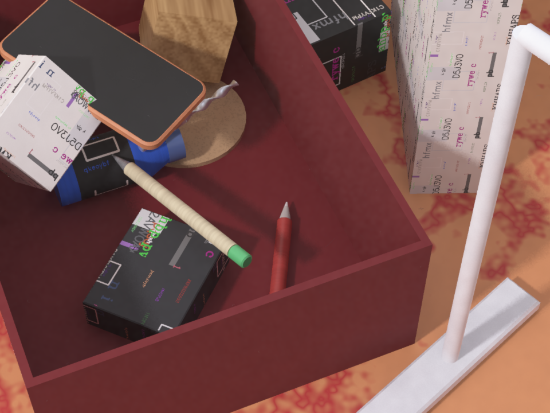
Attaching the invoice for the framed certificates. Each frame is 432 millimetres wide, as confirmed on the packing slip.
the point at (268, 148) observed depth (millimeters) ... 953
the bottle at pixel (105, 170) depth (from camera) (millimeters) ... 895
